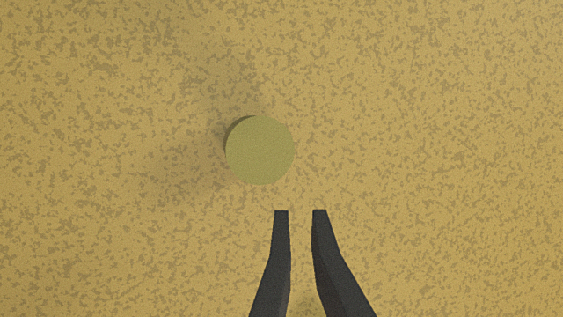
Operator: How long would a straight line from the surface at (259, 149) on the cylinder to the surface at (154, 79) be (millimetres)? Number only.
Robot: 82
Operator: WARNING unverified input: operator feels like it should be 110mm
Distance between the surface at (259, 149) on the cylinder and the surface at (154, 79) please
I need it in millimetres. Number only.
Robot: 82
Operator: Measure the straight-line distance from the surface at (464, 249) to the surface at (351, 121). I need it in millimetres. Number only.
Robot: 133
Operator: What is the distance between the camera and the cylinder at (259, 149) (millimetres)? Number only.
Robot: 191
